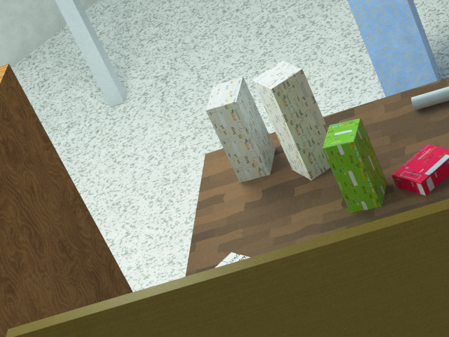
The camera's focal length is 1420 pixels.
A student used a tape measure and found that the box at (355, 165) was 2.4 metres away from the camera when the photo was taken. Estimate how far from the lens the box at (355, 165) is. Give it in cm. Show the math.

Depth = 240.0 cm, as given
There's nothing to calculate: the depth is 240.0 cm.
